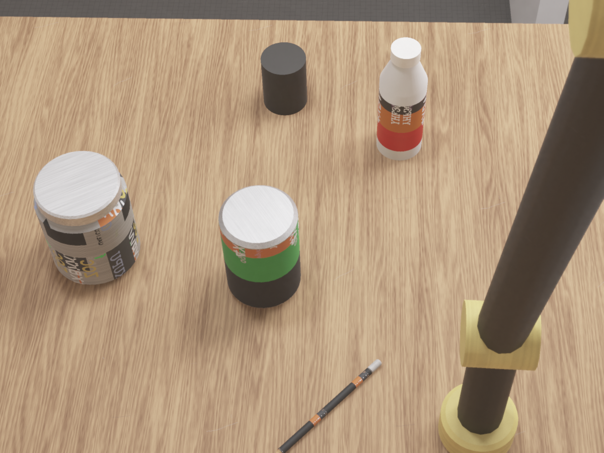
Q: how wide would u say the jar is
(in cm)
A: The jar measures 9cm across.
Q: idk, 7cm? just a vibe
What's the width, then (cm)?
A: The jar has a width of 9cm.
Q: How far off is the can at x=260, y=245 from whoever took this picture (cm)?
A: The range from the camera to the can at x=260, y=245 is 97cm.
